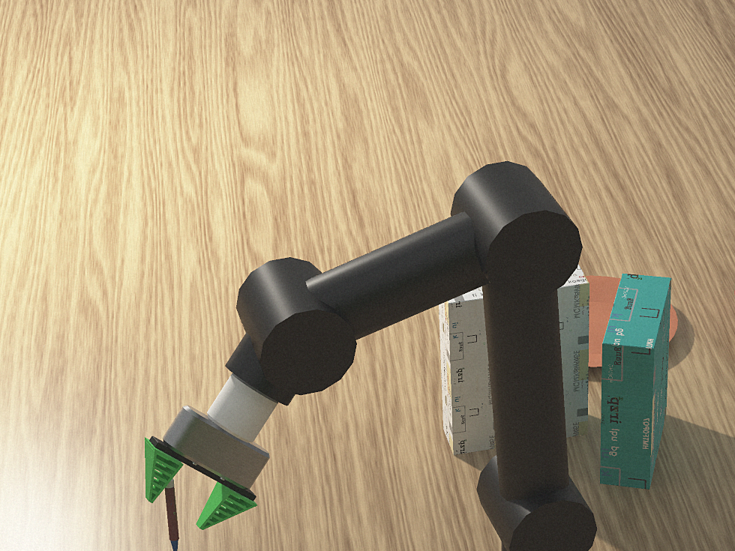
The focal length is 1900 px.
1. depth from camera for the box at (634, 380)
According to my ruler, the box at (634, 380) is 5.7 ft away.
5.7 ft.
